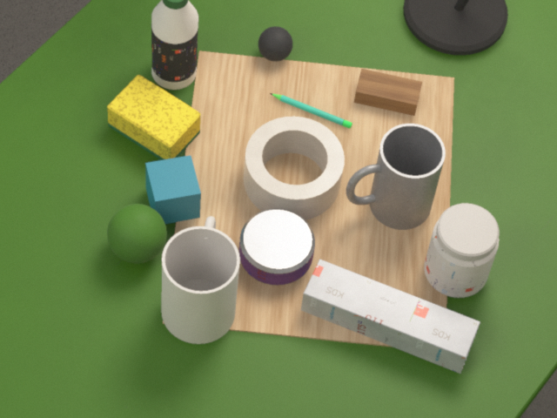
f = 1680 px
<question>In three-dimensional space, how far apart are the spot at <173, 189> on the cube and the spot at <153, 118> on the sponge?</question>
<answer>I'd say 0.4 ft.</answer>
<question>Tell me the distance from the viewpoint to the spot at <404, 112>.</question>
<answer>Somewhere near 6.7 ft.</answer>
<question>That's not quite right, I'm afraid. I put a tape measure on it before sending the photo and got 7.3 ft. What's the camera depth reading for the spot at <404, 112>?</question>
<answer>7.3 ft, as you mentioned.</answer>
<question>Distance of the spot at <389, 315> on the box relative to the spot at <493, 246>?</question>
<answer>0.5 ft</answer>
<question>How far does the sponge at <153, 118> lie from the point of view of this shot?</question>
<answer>Depth: 7 ft.</answer>
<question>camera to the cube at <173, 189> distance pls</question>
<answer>That's 6.8 ft.</answer>
